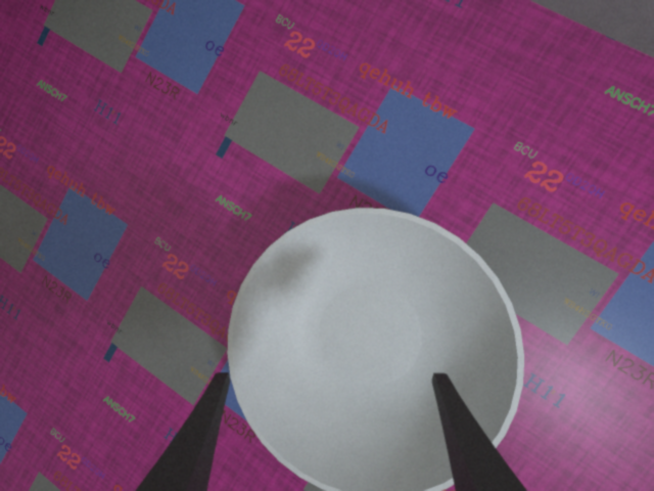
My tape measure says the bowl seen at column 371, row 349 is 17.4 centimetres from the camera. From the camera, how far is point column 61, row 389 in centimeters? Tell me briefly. 21.2 centimetres.
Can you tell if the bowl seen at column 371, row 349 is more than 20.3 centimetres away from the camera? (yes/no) no
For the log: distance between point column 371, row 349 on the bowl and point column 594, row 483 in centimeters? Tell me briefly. Straight line: 11.8 centimetres.
